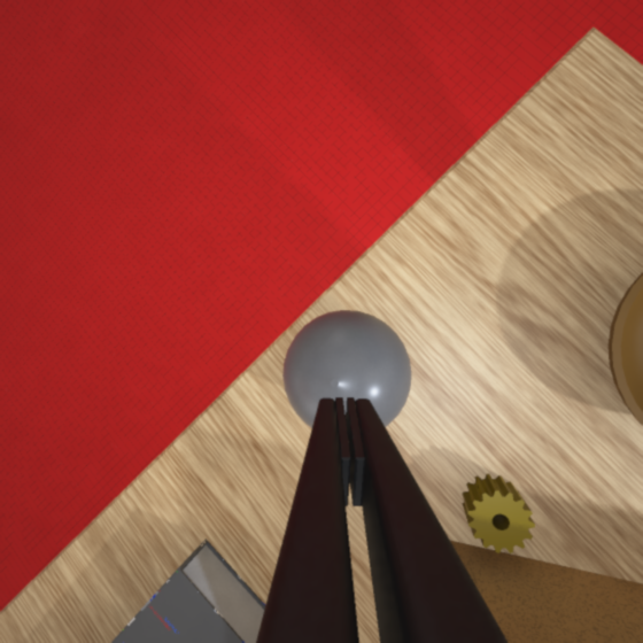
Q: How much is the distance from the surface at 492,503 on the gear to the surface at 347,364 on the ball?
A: approx. 3.7 inches
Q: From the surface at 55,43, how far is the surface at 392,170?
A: approx. 47.7 inches
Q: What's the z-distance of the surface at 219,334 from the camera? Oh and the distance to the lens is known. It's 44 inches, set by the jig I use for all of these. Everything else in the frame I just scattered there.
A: 44 inches
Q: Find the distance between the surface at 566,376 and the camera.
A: approx. 6.9 inches
